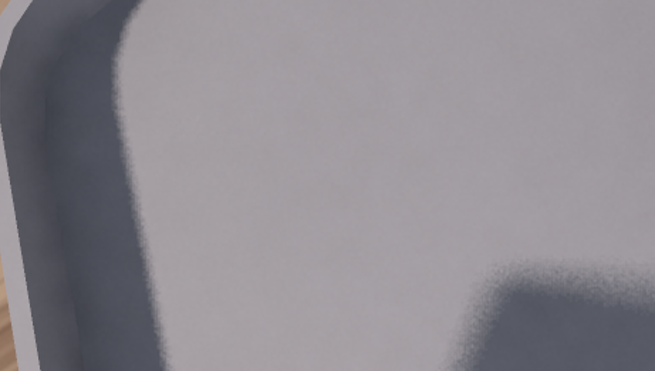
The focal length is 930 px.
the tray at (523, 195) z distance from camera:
182 mm
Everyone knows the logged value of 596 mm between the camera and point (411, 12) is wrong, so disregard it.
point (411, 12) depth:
195 mm
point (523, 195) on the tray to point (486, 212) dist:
8 mm
